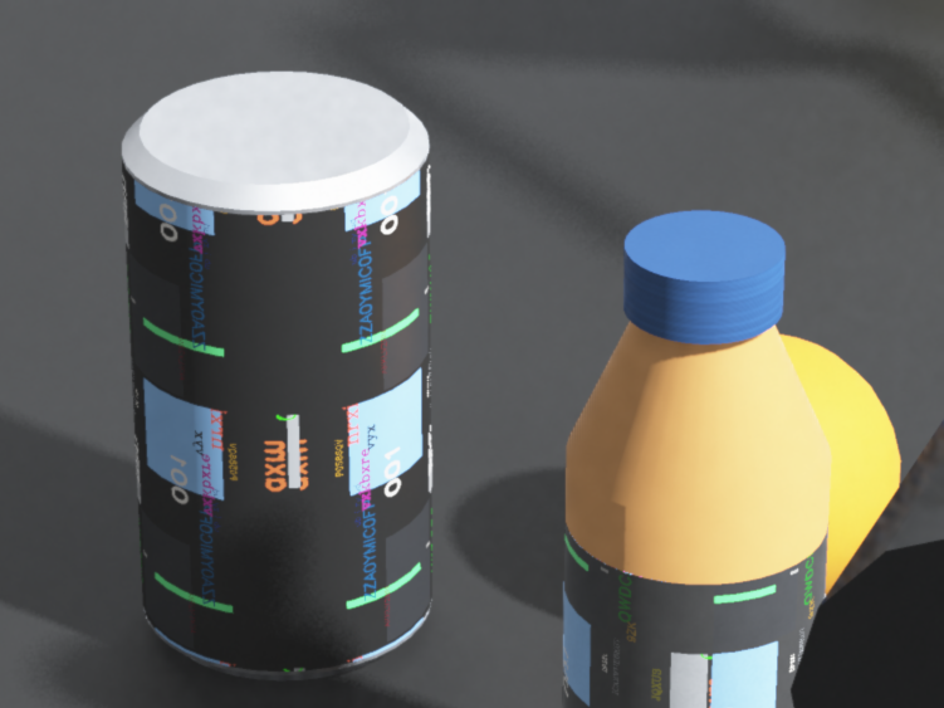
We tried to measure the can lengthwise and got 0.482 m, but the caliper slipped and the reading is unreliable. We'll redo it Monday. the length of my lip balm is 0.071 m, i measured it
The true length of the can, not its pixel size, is 0.134 m.
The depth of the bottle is 0.741 m.
